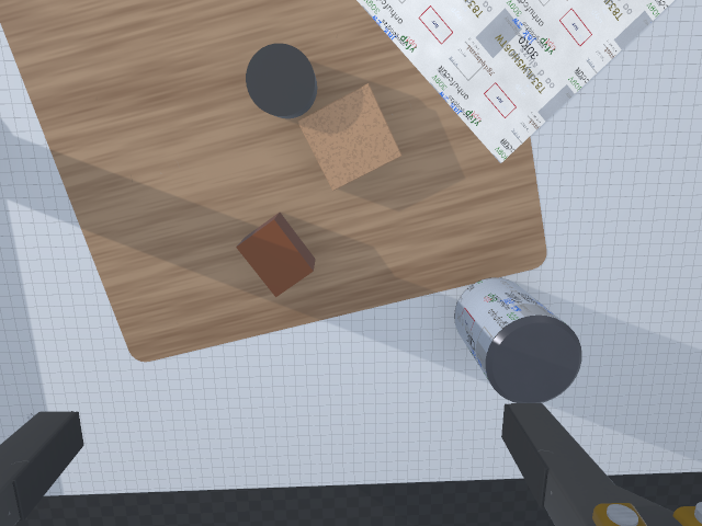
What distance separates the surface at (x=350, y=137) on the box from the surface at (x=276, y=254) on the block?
~11.4 centimeters.
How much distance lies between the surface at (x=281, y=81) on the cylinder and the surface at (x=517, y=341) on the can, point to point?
~26.4 centimeters.
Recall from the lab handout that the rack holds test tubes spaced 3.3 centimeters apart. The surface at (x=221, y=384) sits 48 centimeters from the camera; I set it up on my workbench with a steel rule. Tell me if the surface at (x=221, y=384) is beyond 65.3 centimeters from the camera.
No.
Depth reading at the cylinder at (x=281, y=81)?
~36.6 centimeters.
